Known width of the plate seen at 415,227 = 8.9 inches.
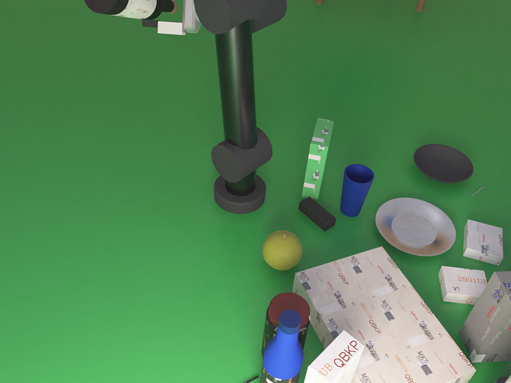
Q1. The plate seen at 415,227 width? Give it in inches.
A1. 8.9 inches

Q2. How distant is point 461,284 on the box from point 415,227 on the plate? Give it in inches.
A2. 9.3 inches

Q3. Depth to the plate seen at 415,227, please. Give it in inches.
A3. 61.5 inches

